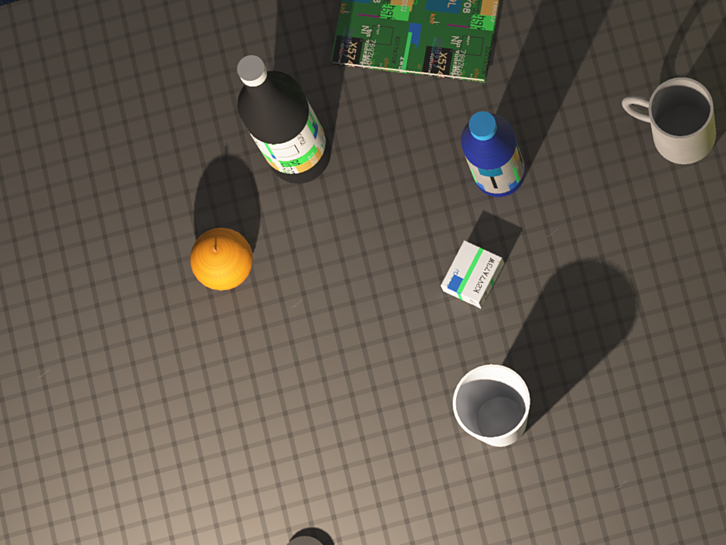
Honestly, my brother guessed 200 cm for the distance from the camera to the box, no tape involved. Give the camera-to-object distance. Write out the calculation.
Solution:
Physical span ≈ 5.3 cm
Endpoints: (452, 264), (493, 284)
Span in the image = √((493 - 452)² + (284 - 264)²) = 46 px
Focal length ≈ 2770 px
Depth = focal length × physical span / span in the image = 2770 × 5.3 / 46 = 319.2 cm
